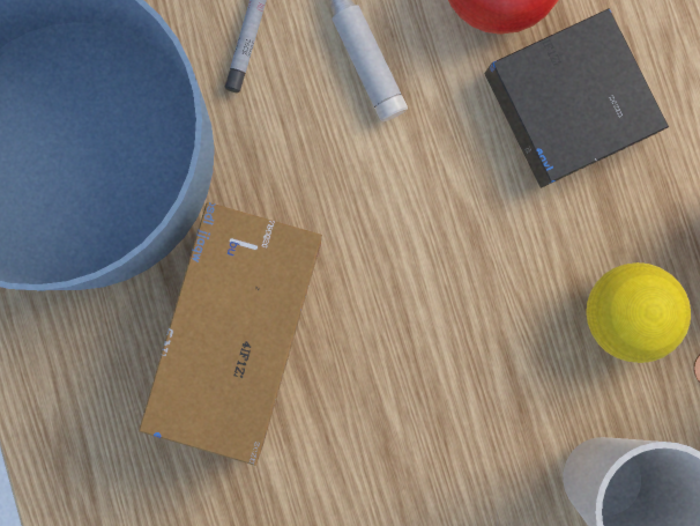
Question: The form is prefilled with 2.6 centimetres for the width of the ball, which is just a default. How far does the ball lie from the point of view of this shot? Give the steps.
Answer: Real span ≈ 5.5 cm
Edge pixels: (601, 276), (674, 349)
Apparent span = √((674 − 601)² + (349 − 276)²) = 103 px
Focal length ≈ 1040 px
Distance = focal length × real span / apparent span = 1040 × 5.5 / 103 = 55.5 cm
